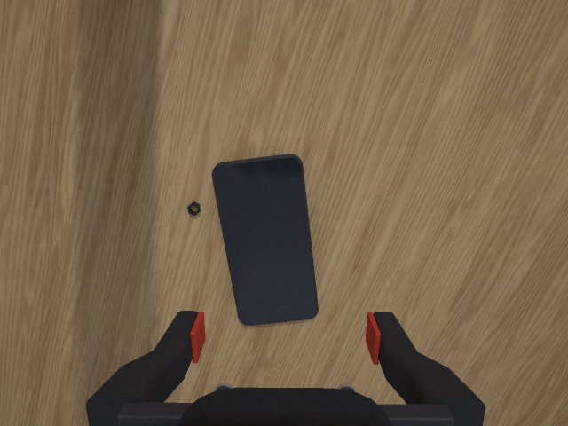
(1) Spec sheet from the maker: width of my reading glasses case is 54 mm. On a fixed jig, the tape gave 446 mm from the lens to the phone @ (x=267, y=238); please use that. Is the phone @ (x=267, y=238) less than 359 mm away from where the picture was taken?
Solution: no
